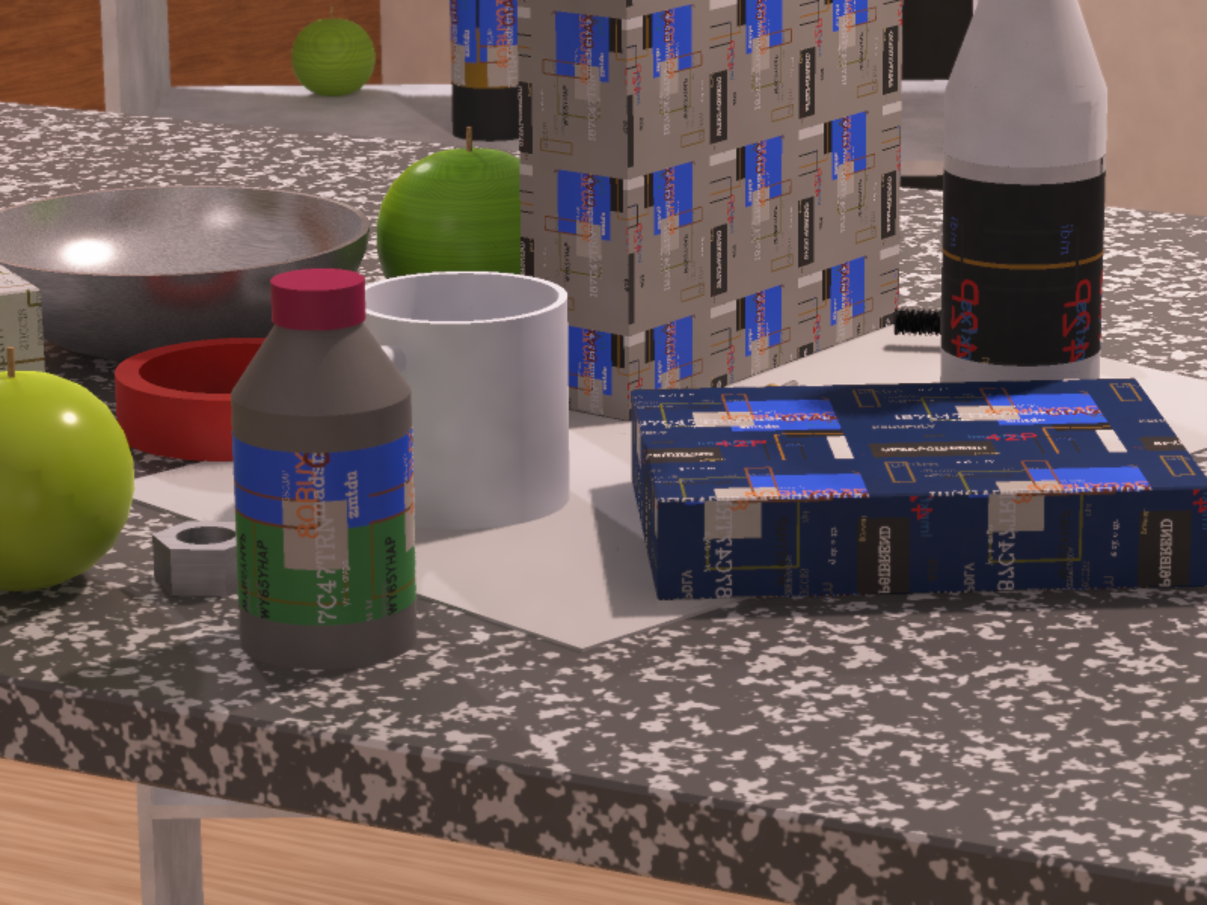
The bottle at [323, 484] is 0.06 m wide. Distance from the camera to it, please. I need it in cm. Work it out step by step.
Physical span ≈ 6.0 cm, as given
Edge pixels: (234, 471), (412, 466)
Apparent span = √((412 − 234)² + (471 − 466)²) = 178 px
Focal length ≈ 3840 px
Distance from the camera = focal length × physical span / apparent span = 3840 × 6.0 / 178 = 129.4 cm
